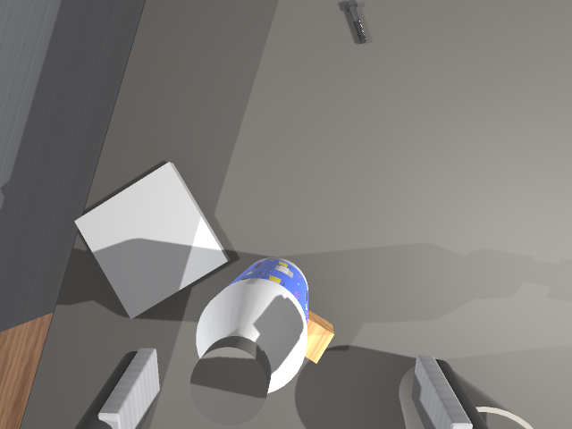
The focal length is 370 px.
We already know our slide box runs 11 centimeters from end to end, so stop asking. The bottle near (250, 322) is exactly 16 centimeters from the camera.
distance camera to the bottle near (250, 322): 16 centimeters
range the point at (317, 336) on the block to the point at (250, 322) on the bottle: 13 centimeters
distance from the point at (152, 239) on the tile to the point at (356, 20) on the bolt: 23 centimeters
